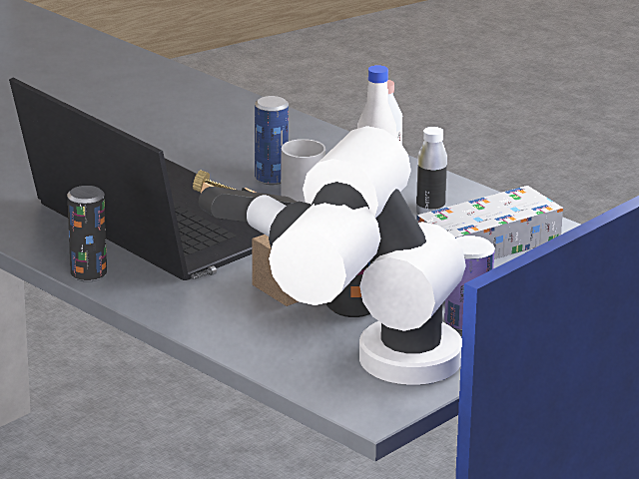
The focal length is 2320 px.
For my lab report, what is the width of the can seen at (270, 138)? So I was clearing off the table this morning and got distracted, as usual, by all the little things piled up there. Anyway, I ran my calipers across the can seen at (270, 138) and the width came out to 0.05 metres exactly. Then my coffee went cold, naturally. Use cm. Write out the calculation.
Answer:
Physical span ≈ 5.0 cm (your figure)
There's nothing to calculate: the width is 5.0 cm.
